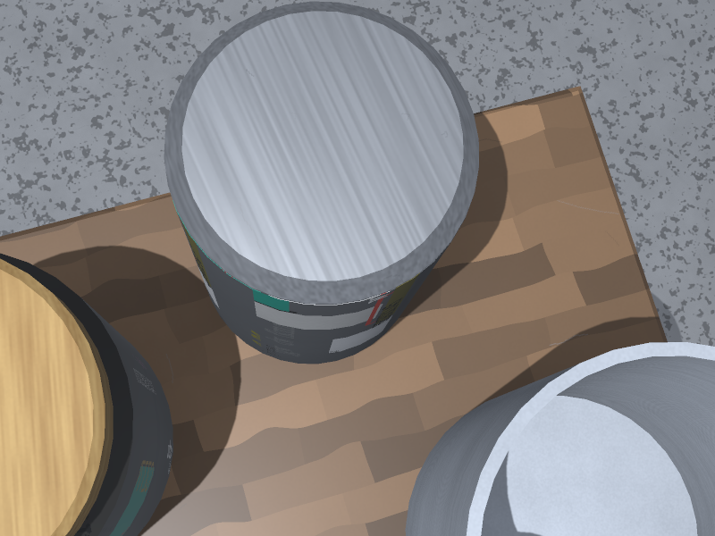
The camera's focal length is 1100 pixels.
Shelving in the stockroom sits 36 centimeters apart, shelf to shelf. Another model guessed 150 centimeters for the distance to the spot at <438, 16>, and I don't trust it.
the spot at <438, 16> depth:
134 centimeters.
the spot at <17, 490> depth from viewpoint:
22 centimeters.
